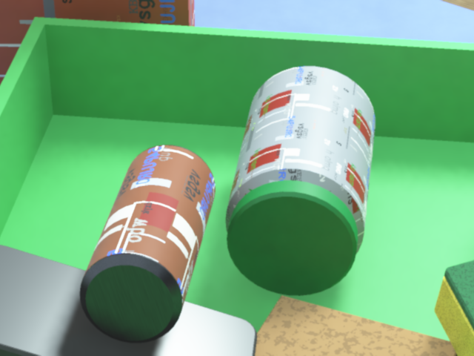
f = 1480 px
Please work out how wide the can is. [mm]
51
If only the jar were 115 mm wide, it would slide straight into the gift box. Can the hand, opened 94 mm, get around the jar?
yes
